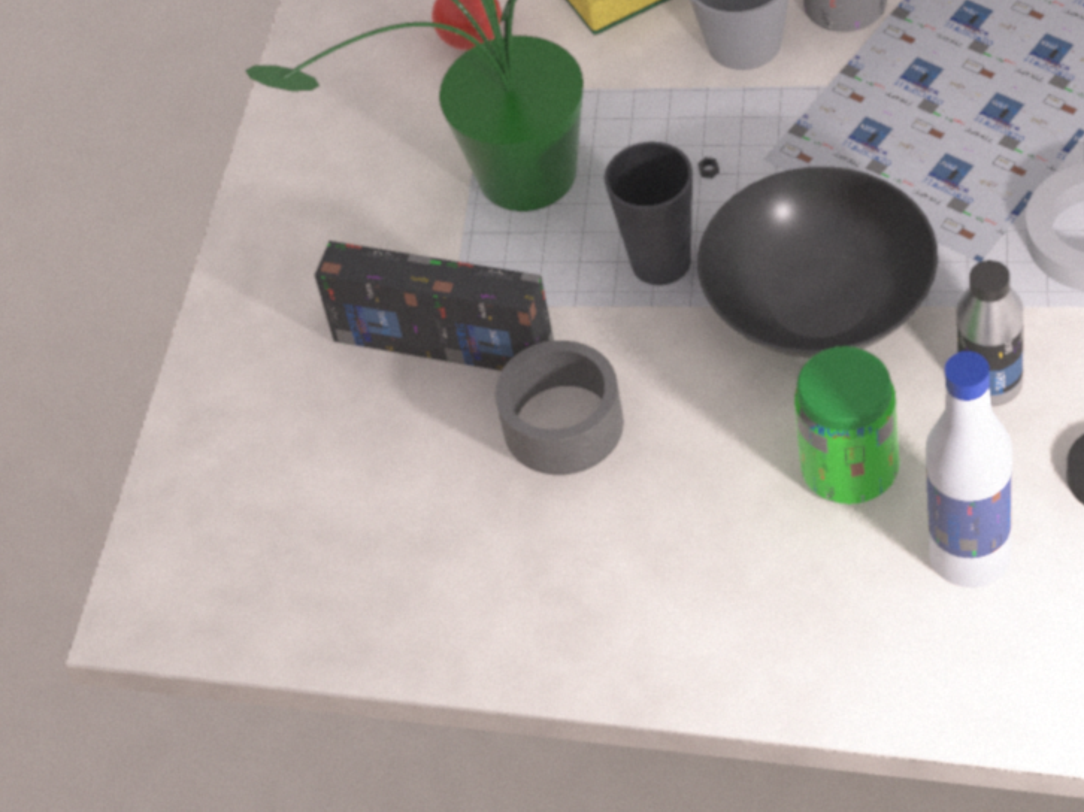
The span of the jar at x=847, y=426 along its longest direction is 0.12 m.
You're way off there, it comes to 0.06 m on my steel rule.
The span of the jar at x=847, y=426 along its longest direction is 0.06 m.
